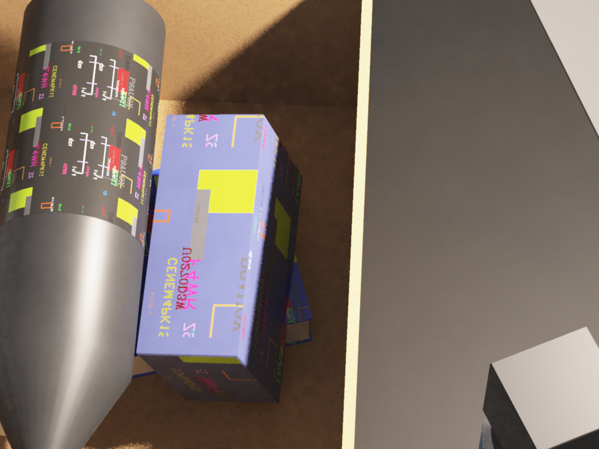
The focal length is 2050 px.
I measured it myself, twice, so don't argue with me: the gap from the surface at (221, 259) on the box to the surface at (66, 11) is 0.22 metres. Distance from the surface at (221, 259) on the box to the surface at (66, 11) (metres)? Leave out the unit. 0.22
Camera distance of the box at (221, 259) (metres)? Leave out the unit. 1.47
